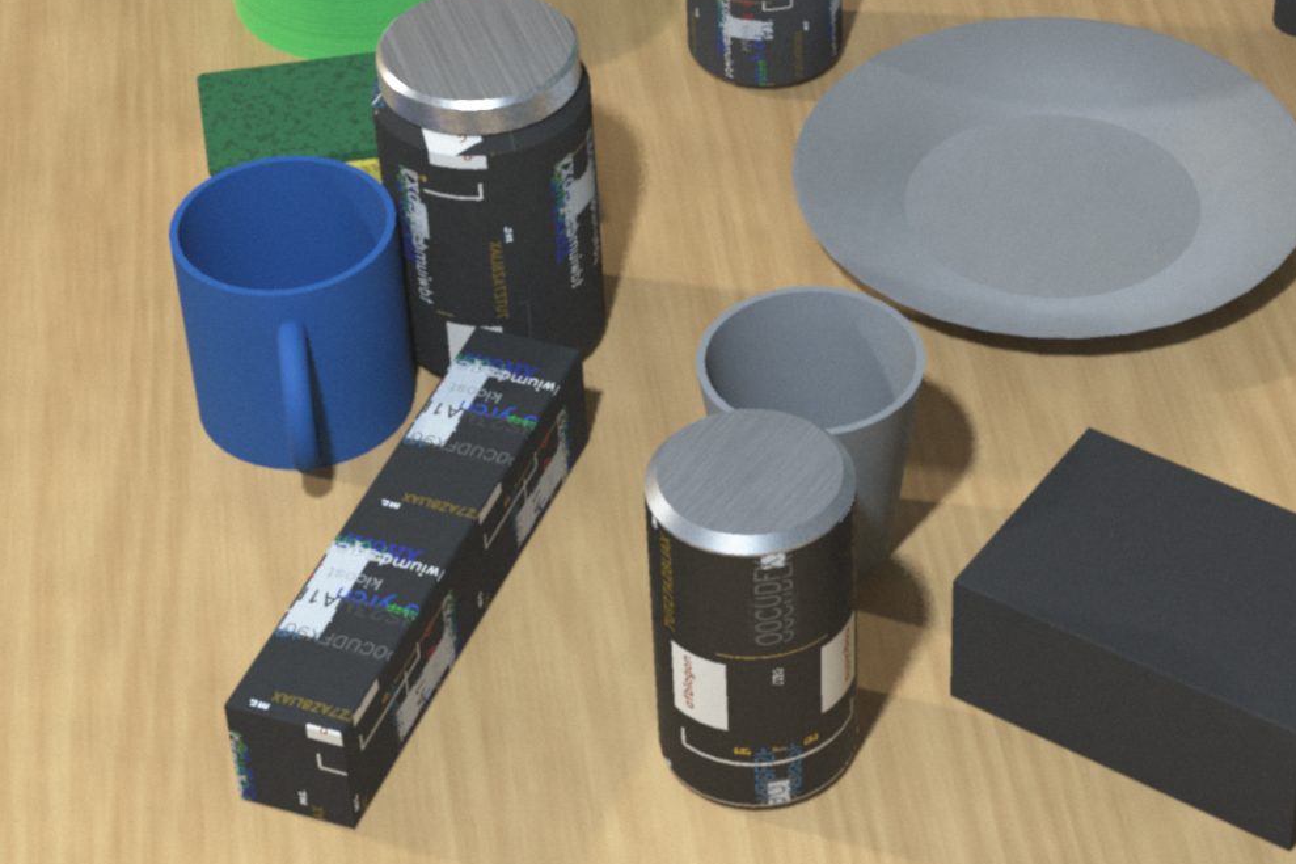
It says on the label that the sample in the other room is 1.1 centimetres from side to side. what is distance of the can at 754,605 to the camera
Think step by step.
True size ~ 6.4 cm
Edge pixels: (651, 607), (856, 607)
Apparent size = 856 - 651 = 205 px
Focal length ~ 3440 px
Depth = focal length * true size / apparent size = 3440 * 6.4 / 205 = 107.4 cm
